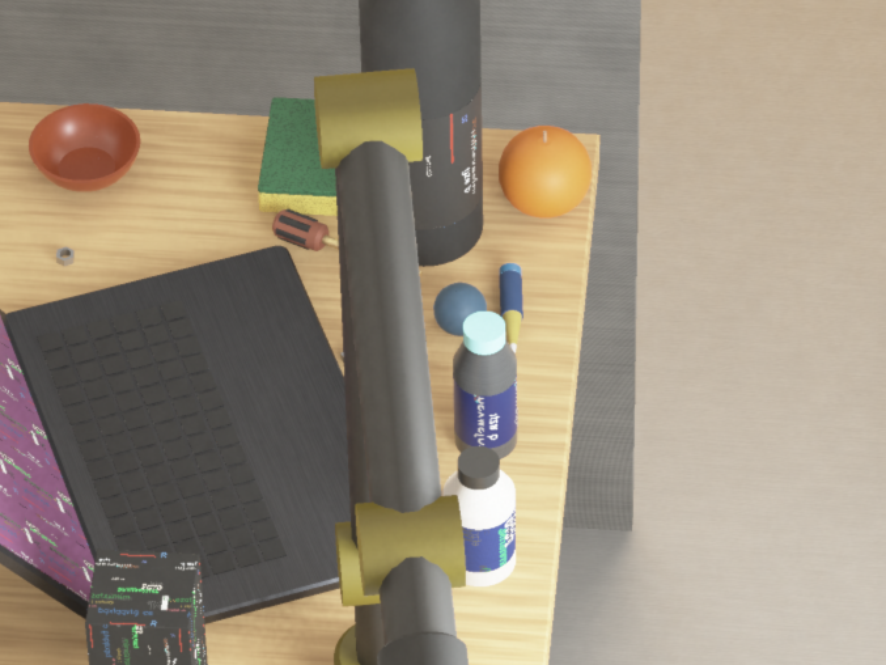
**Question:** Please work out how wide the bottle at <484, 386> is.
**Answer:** Approx. 0.04 metres

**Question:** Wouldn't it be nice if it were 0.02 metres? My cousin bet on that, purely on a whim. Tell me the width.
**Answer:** Approx. 0.04 metres

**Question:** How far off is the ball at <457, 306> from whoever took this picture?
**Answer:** Approx. 3.97 metres

